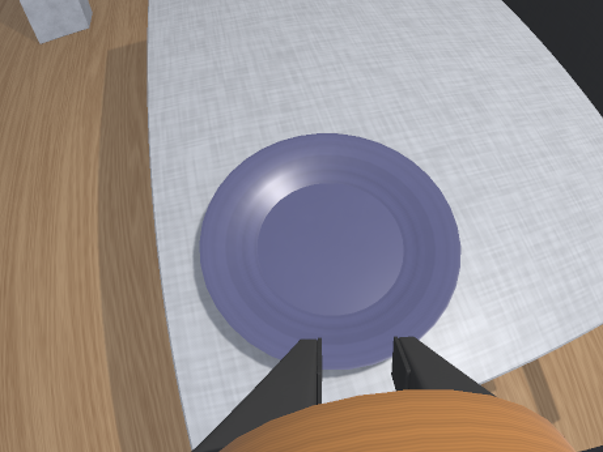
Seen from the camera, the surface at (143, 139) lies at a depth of 1.236 meters.
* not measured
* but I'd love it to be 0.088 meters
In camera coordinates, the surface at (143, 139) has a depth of 1.236 meters.
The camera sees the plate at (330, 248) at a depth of 0.38 meters.
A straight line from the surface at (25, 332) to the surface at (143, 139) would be 0.679 meters long.
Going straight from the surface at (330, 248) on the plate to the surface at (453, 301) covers 0.122 meters.
